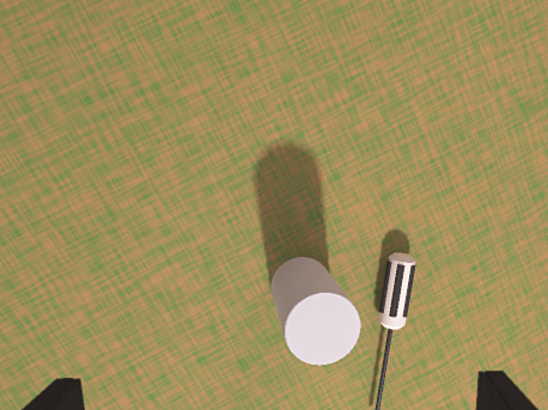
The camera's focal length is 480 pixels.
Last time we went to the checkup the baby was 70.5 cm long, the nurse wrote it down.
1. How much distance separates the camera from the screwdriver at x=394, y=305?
Maybe 32 cm.
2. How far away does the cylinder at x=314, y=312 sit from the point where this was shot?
It's about 25.5 cm away.
